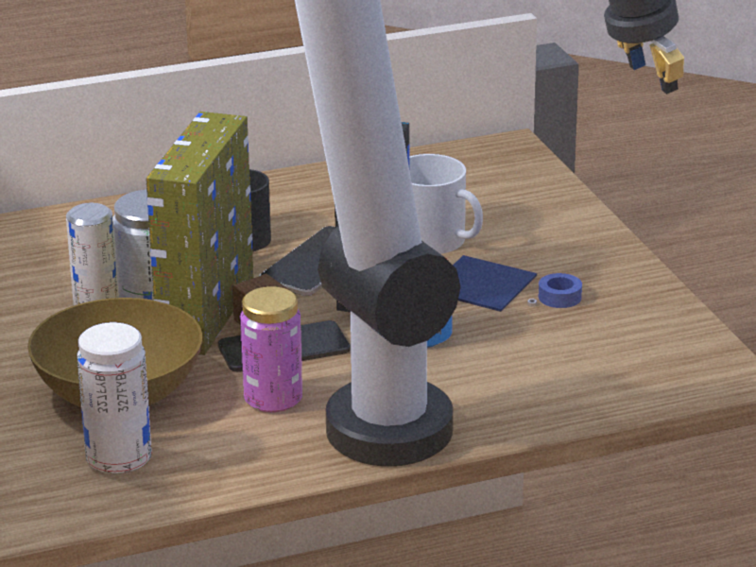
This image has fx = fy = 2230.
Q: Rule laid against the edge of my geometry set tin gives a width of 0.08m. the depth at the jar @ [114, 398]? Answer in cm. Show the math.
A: Actual size: about 6.8 cm
Edges: (81, 400), (148, 396)
Apparent size = sqrt((148 - 81)^2 + (400 - 396)^2) = 67 px
Distance from the camera = focal length * actual size / apparent size = 2230 * 6.8 / 67 = 226.3 cm
